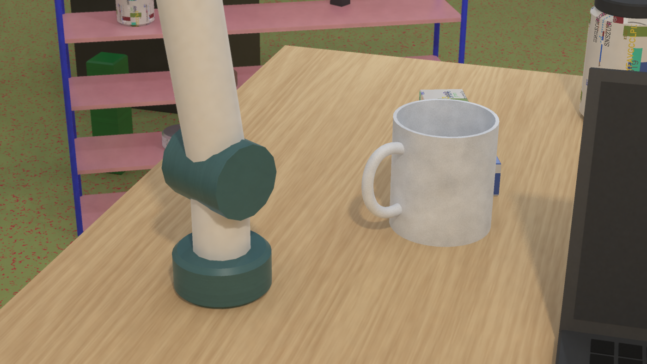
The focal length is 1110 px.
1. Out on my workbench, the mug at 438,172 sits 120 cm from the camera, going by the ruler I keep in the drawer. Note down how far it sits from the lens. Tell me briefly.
120 cm, going by the figure you gave.
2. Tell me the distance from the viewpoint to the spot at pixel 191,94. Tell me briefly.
102.5 cm.
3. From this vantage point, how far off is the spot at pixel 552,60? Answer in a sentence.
The depth is 444.8 cm.
